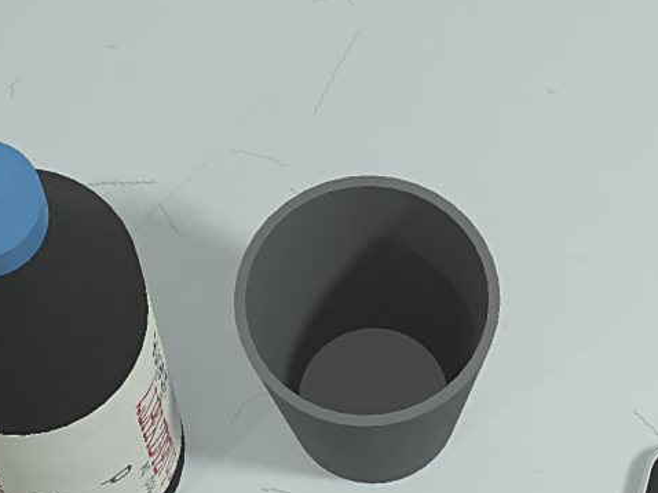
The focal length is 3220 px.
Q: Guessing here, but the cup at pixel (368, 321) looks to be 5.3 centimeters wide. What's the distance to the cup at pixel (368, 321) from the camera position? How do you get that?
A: True span ~ 7.0 cm
Opposite edges: (239, 268), (476, 374)
Span in the image = sqrt((476 - 239)**2 + (374 - 268)**2) = 260 px
Depth = focal length * true span / span in the image = 3220 * 7.0 / 260 = 86.7 cm
